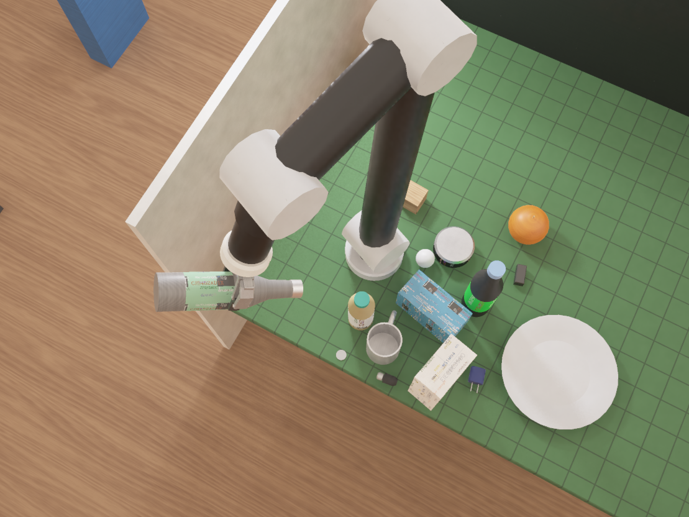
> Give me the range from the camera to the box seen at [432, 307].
approx. 141 centimeters
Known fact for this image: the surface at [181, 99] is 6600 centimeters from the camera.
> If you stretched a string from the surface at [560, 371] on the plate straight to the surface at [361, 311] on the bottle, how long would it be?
approx. 43 centimeters
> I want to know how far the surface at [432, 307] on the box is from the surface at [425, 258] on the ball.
approx. 12 centimeters
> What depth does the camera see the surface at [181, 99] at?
About 240 centimeters, going by the photo. Is 6600 centimeters a typo?
